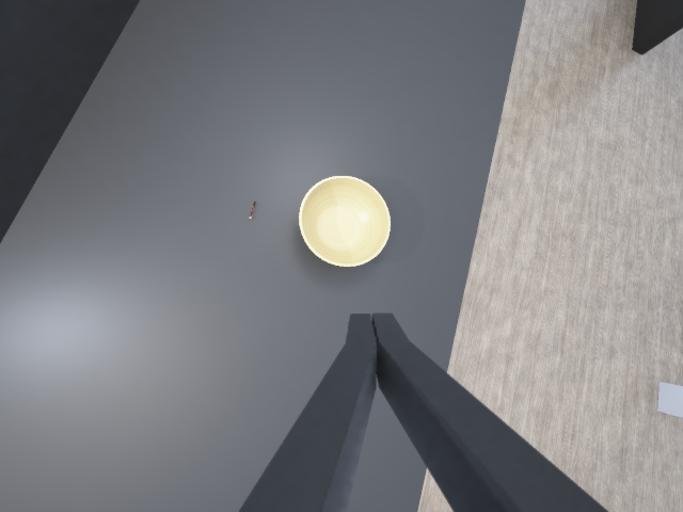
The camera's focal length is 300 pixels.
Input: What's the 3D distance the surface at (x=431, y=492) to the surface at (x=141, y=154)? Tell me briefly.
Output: Roughly 53.2 in in a straight line.
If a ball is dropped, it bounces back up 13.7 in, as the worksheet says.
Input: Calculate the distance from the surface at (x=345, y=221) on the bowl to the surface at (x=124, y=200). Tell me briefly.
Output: Approximately 11.1 in.
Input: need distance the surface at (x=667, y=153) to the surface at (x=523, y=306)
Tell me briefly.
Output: About 51.3 in, straight-line.
